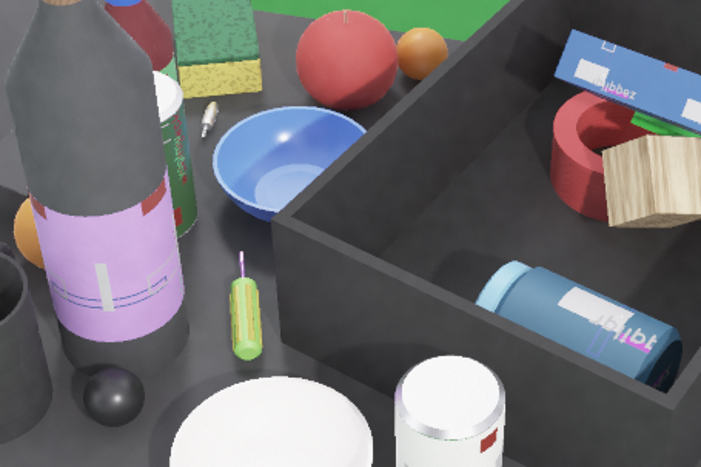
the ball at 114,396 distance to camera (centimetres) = 105
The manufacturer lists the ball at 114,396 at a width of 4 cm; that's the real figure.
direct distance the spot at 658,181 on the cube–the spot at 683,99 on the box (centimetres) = 7
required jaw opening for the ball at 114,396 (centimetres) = 4
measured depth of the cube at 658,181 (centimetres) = 119
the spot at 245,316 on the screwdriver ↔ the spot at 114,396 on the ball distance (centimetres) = 12
